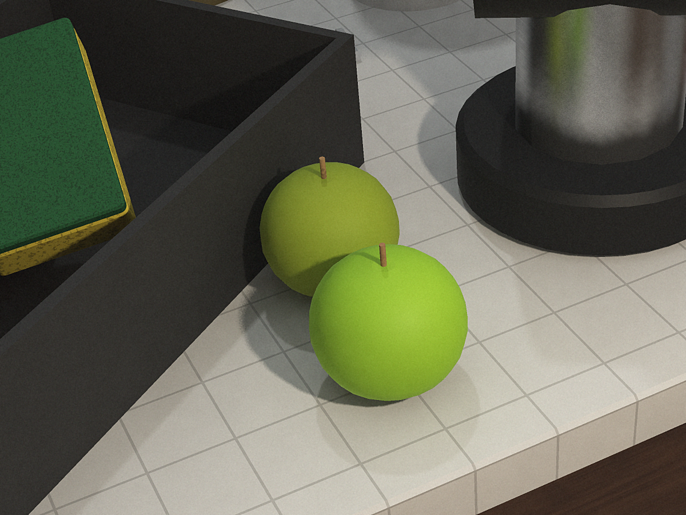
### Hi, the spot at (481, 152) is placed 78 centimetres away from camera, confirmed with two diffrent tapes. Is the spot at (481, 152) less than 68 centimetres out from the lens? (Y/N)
N

